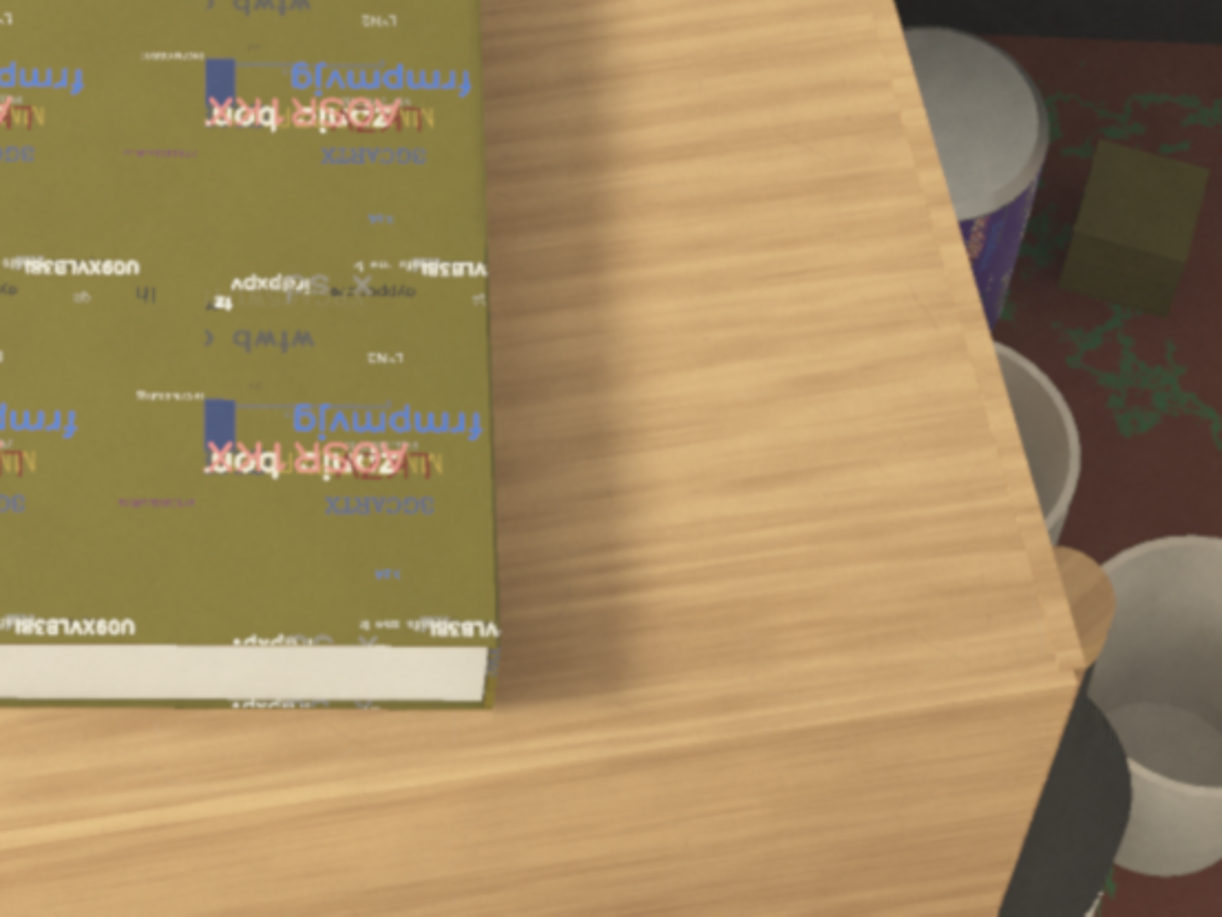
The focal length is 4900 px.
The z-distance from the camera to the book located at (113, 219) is 111 cm.
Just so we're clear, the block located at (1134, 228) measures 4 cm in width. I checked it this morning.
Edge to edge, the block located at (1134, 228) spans 4 cm.
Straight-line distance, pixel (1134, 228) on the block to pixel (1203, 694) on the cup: 17 cm.
